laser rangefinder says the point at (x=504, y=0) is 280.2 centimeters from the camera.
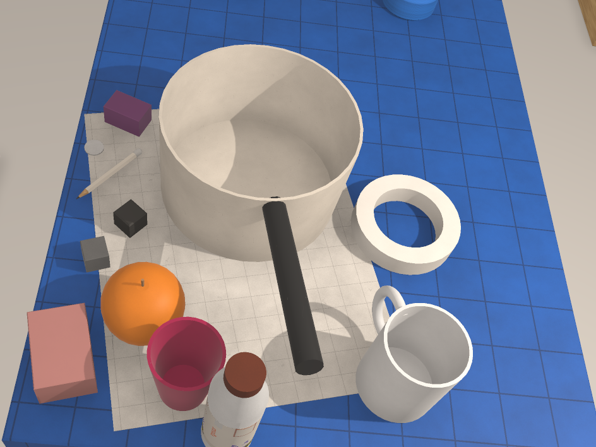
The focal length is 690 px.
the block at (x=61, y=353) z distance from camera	72.1 centimeters.
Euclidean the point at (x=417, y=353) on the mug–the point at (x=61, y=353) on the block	41.3 centimeters.
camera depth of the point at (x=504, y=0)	280.2 centimeters.
